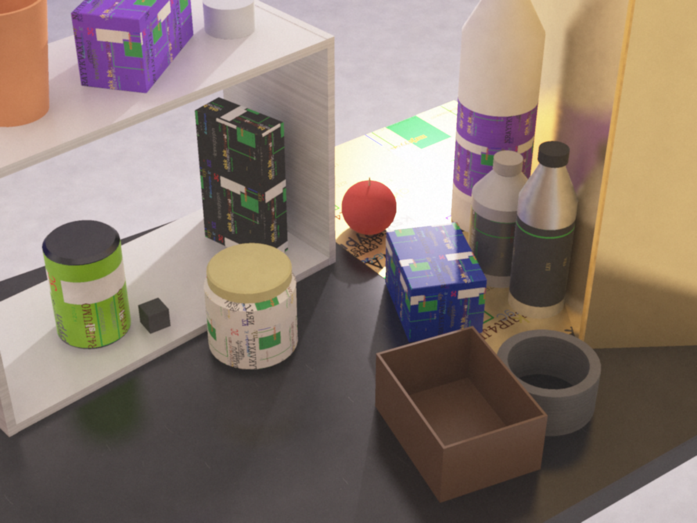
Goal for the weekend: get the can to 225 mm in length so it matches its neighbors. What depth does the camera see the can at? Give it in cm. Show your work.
Physical size: about 12.6 cm
Endpoints: (77, 221), (99, 347)
Apparent size = sqrt((99 - 77)^2 + (347 - 221)^2) = 128 px
Focal length: about 1190 px
Distance from the camera = focal length * physical size / apparent size = 1190 * 12.6 / 128 = 117.1 cm
